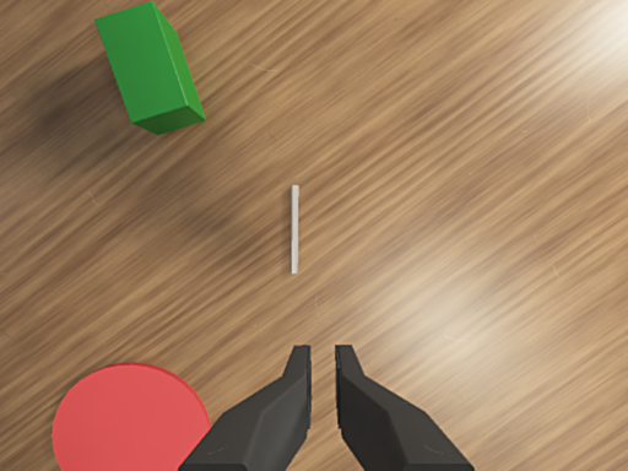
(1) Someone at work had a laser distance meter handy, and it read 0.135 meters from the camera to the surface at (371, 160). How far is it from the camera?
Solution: The camera is 0.135 meters from the surface at (371, 160).
